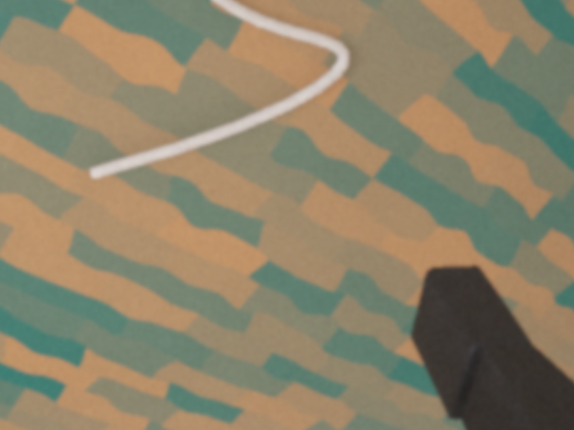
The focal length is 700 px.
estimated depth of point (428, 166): 40 centimetres.
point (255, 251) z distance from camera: 41 centimetres.
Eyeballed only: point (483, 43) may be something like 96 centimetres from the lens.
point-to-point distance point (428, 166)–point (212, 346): 17 centimetres.
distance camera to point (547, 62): 38 centimetres.
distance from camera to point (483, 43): 37 centimetres.
